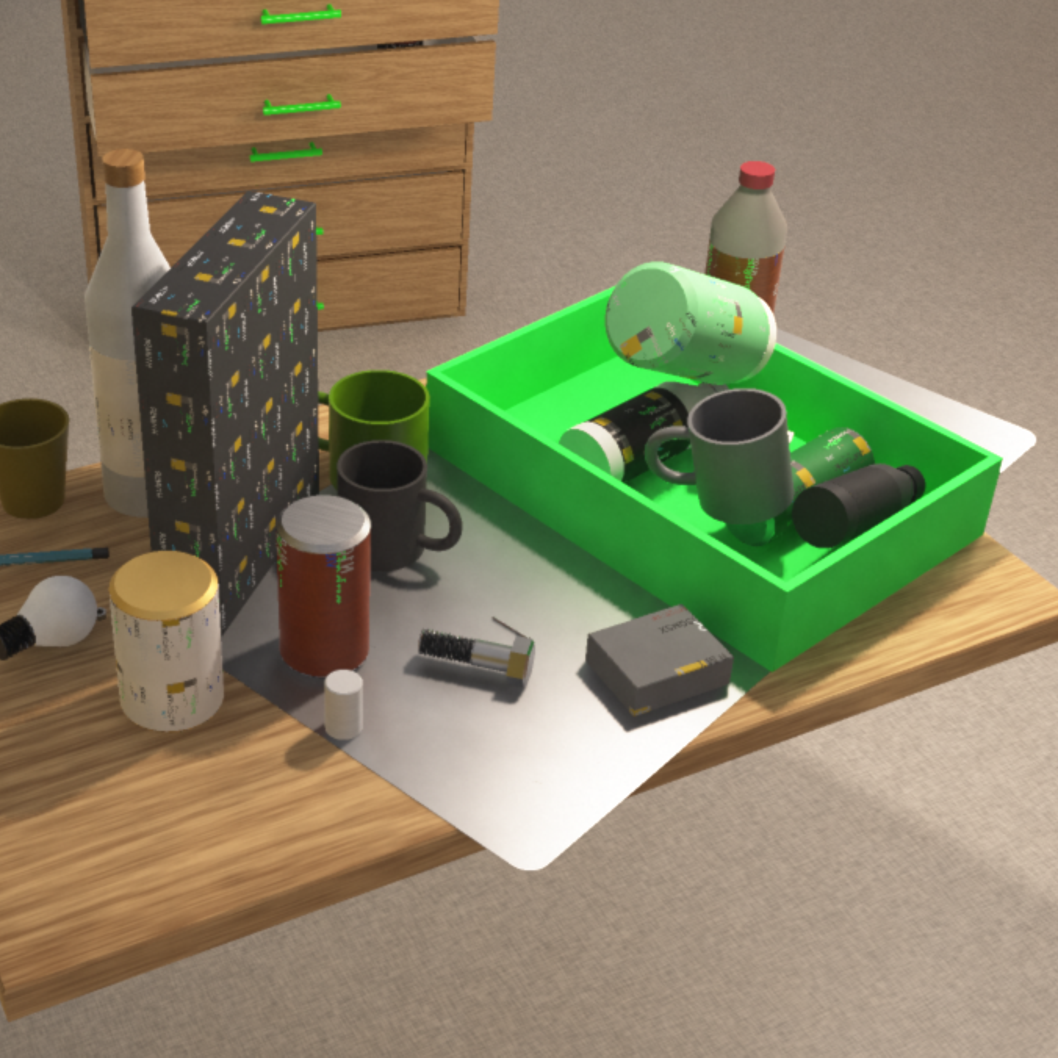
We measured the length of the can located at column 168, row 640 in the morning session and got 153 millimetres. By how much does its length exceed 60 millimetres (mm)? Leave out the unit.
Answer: 93
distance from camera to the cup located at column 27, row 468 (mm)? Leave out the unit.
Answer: 1717
